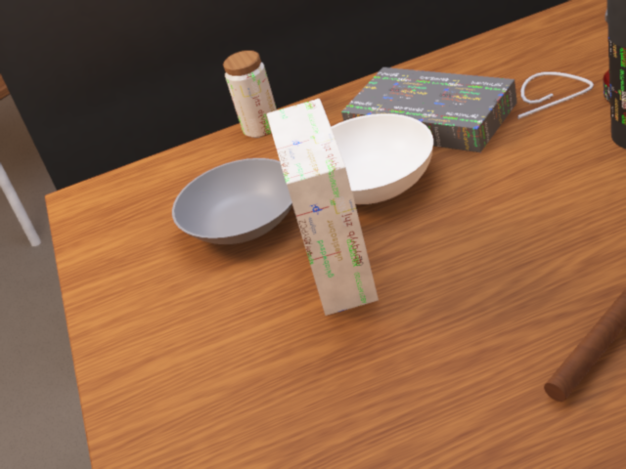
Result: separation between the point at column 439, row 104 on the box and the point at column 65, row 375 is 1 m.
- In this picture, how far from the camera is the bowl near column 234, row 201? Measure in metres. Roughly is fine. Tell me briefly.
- 1.1 m.
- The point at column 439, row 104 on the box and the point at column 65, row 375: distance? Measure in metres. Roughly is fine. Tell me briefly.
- I get 1 m.
